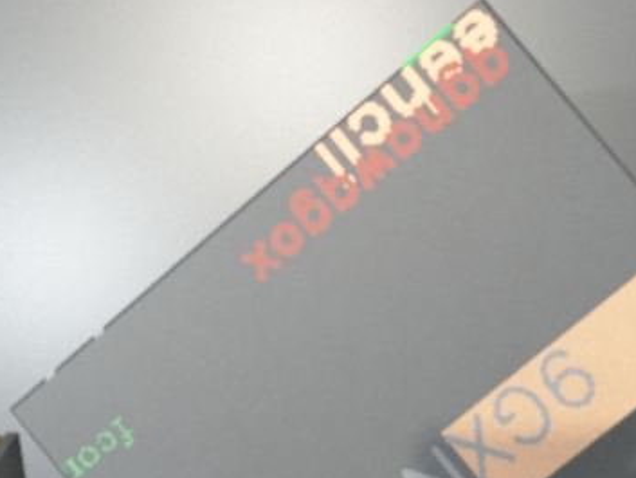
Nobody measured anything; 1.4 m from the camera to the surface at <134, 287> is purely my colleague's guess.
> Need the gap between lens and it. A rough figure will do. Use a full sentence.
The surface at <134, 287> sits 0.24 m from the camera.
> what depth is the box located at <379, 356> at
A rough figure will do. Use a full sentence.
Along the camera's viewing axis, the box located at <379, 356> is 0.13 m out.
